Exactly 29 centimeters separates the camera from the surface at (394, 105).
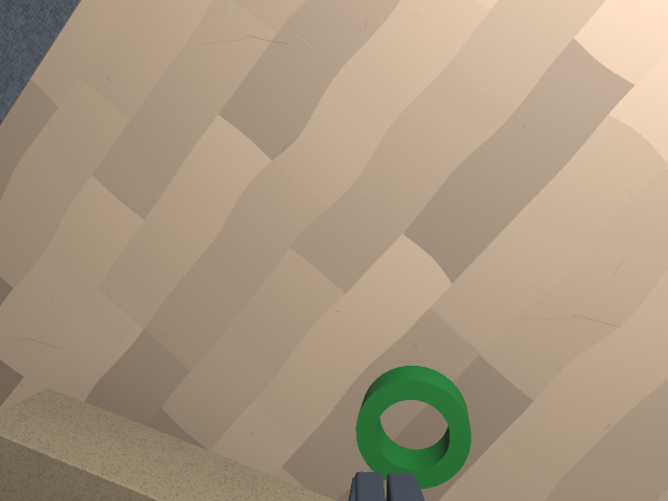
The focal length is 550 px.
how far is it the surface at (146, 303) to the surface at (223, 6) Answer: 17.4 centimeters
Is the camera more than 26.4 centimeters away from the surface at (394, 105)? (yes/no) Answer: yes
